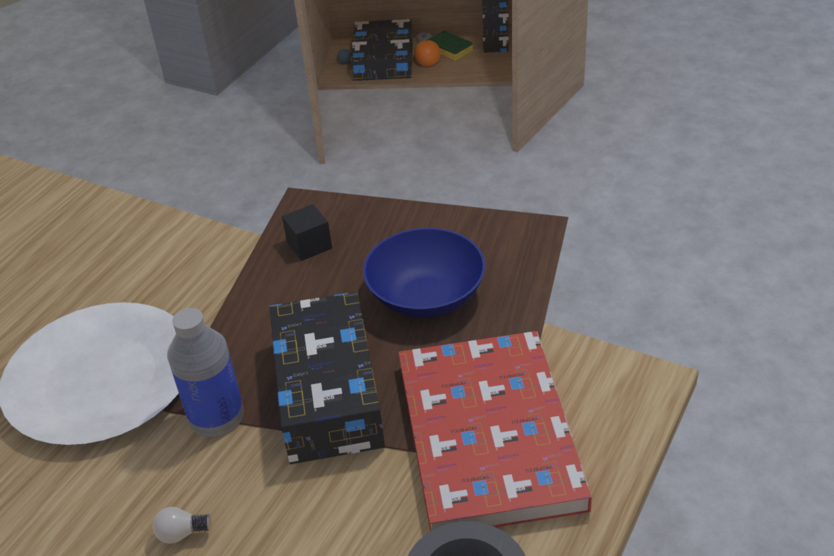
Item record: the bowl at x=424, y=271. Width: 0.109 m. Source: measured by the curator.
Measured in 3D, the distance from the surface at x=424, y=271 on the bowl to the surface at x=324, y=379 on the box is 0.192 m.
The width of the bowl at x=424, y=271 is 0.109 m.
